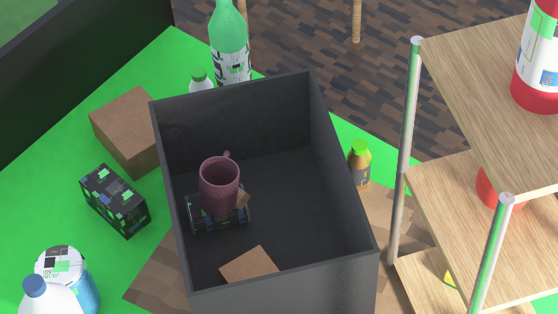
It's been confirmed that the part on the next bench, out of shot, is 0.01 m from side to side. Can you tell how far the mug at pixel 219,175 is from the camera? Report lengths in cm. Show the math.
Real size ≈ 6.7 cm
Edge pixels: (199, 182), (238, 183)
Size in the image = sqrt((238 - 199)^2 + (183 - 182)^2) = 39 px
Focal length ≈ 860 px
Distance from the camera = focal length * real size / size in the image = 860 * 6.7 / 39 = 147.7 cm
